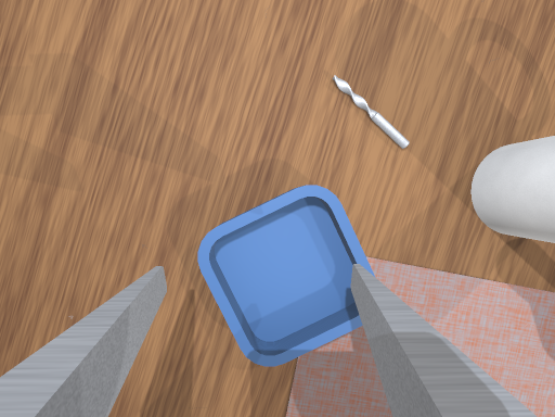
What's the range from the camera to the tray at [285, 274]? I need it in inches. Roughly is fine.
8
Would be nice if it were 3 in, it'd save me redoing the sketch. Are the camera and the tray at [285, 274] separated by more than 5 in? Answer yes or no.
Yes.
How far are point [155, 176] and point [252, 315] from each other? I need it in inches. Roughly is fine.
5
